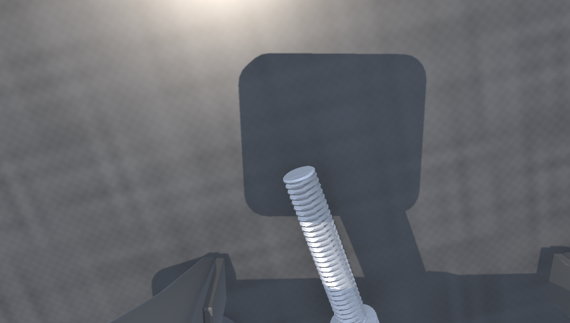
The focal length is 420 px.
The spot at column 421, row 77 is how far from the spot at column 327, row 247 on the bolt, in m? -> 0.05 metres
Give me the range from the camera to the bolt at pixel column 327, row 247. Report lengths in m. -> 0.1 metres
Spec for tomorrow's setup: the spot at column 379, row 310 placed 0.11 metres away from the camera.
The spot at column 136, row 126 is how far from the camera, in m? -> 0.1 metres
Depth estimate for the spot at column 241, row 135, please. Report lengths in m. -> 0.1 metres
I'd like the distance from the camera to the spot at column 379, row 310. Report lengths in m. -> 0.12 metres
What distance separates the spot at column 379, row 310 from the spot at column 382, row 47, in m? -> 0.07 metres
